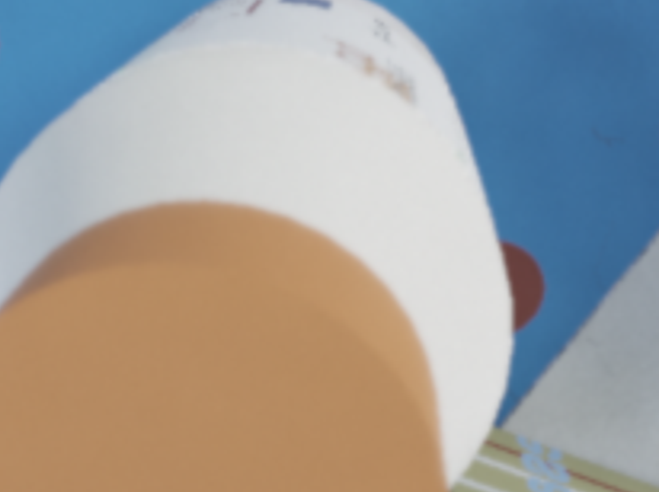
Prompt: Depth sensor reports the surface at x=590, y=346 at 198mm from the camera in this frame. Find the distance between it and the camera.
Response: 198mm

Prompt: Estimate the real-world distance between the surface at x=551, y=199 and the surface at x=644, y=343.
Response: 28mm

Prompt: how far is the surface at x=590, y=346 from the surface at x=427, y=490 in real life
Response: 122mm

